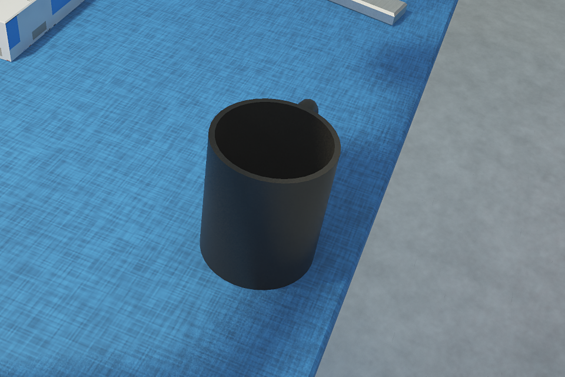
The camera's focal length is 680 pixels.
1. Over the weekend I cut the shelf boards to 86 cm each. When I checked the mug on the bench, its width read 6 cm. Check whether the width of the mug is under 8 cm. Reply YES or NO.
YES
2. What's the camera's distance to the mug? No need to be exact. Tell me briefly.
Depth: 31 cm.
